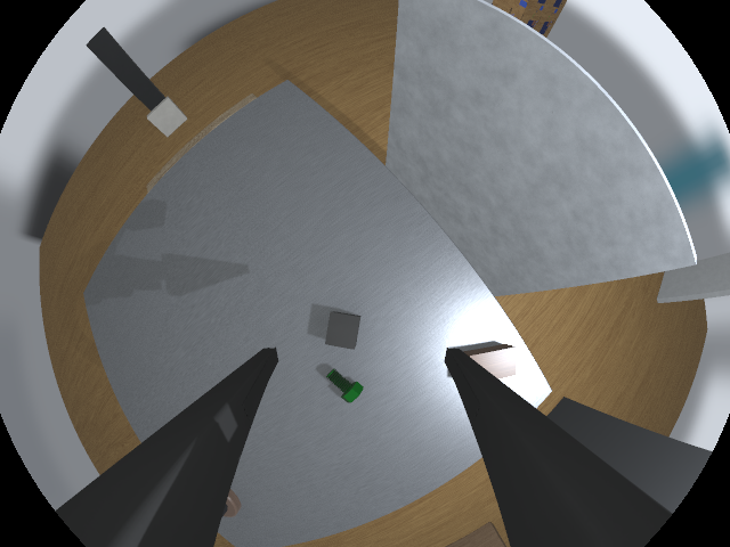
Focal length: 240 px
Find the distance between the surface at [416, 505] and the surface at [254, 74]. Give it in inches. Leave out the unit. 140.1
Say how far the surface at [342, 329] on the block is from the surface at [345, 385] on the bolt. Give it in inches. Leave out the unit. 2.7
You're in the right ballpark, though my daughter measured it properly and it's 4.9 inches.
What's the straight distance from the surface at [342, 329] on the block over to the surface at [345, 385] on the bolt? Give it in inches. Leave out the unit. 4.9
